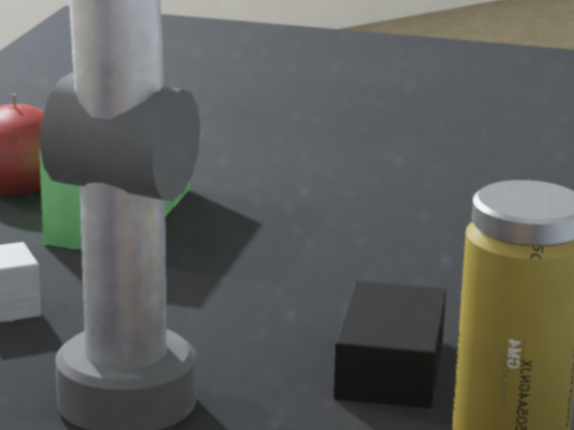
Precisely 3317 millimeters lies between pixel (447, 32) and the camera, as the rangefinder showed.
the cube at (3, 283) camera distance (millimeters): 758
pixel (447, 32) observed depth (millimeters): 3317
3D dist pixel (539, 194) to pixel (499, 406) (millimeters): 85
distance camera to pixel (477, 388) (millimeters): 642
